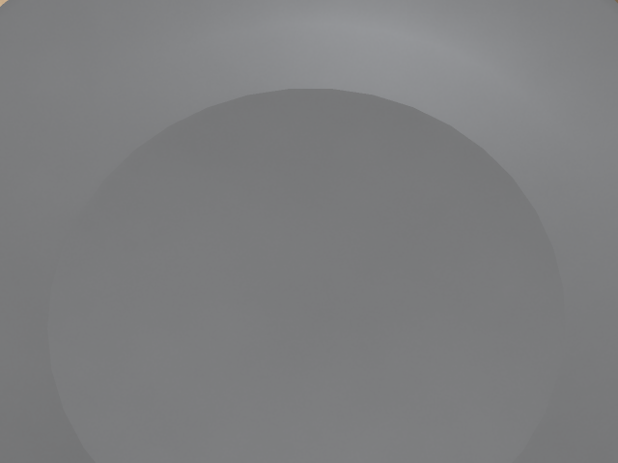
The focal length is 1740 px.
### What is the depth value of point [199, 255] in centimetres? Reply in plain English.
Its depth is about 46.4 cm.

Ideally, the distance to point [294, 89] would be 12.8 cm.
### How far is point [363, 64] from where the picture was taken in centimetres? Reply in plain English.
The camera is 48.7 cm from point [363, 64].

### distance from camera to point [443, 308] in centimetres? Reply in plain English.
Estimated at 45.5 cm.

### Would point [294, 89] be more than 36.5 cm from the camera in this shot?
yep

